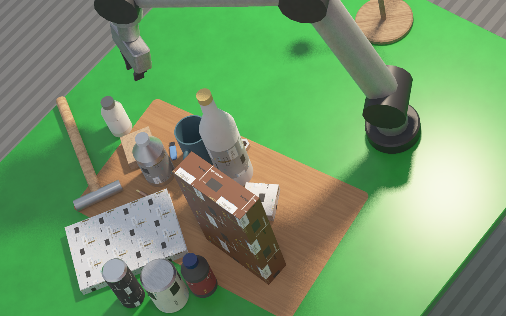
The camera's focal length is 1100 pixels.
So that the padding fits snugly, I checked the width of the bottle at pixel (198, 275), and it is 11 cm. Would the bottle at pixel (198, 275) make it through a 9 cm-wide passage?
no
